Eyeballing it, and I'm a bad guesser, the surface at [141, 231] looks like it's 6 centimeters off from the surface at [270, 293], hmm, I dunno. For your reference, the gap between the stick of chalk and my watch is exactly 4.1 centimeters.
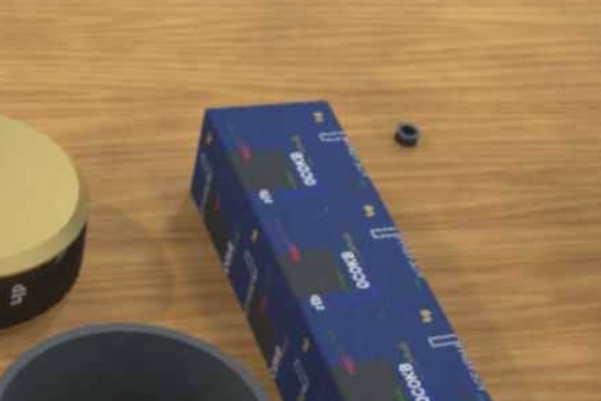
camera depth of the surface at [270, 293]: 54.4 centimeters
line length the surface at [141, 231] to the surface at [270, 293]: 7.3 centimeters
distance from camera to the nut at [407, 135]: 66 centimeters
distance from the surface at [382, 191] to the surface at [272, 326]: 11.2 centimeters
